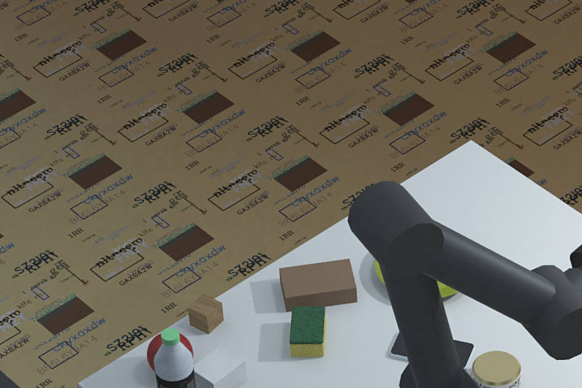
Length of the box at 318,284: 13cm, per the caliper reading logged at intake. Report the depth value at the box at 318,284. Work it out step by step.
Actual size = 13.0 cm (given)
Edge pixels: (281, 290), (354, 280)
Apparent size = sqrt((354 - 281)**2 + (290 - 280)**2) = 74 px
Focal length ~ 2520 px
Depth = focal length * actual size / apparent size = 2520 * 13.0 / 74 = 442.7 cm
